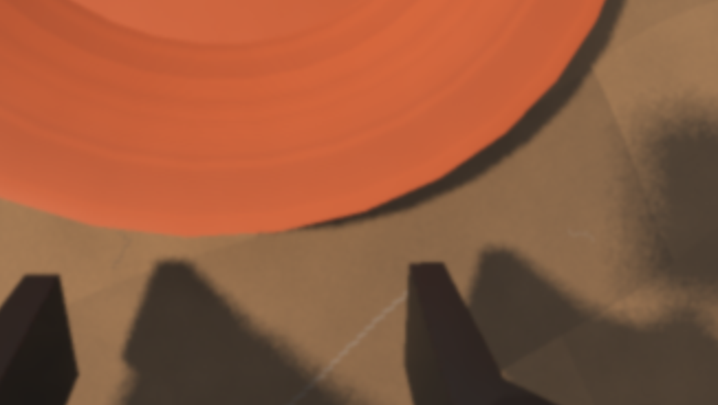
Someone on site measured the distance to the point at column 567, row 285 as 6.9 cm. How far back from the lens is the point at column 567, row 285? 6.9 cm
